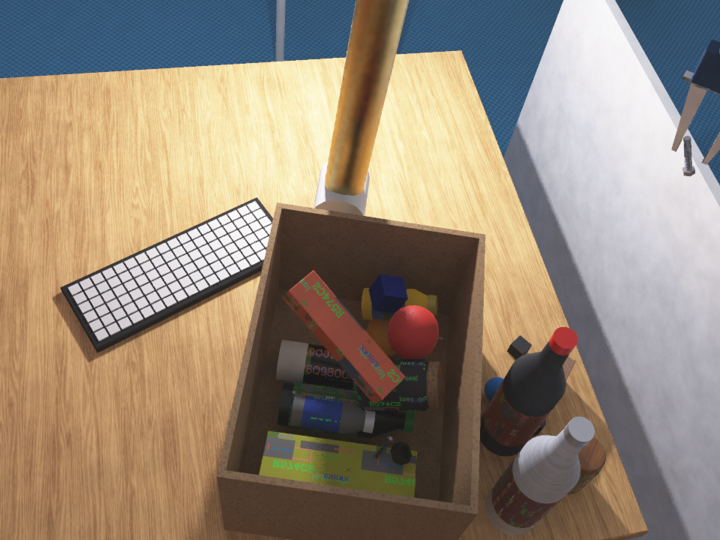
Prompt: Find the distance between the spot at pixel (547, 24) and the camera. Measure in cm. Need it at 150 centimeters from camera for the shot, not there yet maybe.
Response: Approx. 300.7 centimeters

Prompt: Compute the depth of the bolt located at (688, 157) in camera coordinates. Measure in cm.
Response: Approx. 108.2 centimeters

